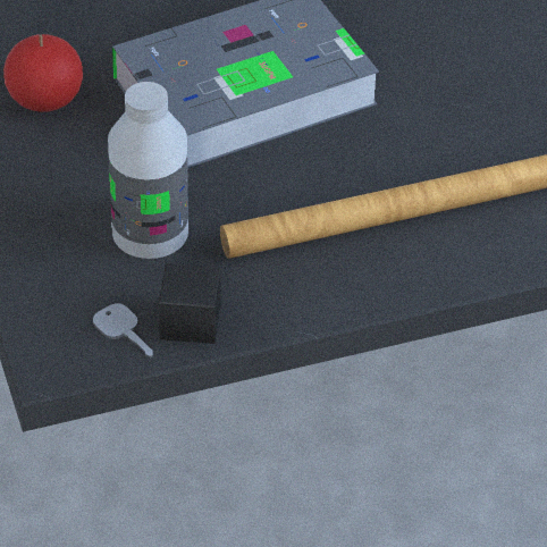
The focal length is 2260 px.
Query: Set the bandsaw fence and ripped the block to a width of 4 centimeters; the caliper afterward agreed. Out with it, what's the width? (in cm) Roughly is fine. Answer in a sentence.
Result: The width across the block works out to 4 centimeters.
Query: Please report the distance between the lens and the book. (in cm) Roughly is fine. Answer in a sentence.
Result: The book has a depth from the camera of 168 centimeters.
